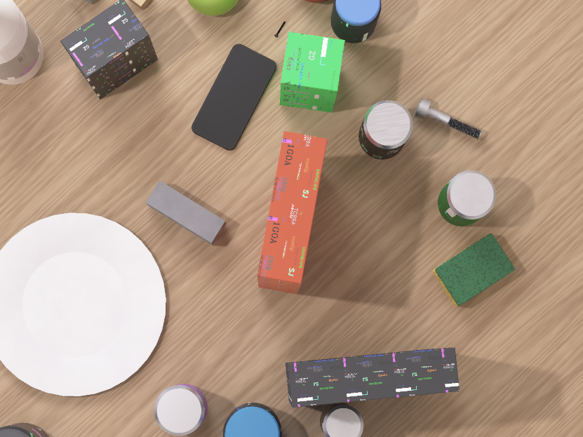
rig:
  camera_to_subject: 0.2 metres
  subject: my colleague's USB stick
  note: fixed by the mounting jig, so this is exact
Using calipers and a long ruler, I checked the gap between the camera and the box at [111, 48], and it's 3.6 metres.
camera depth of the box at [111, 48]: 3.6 metres.
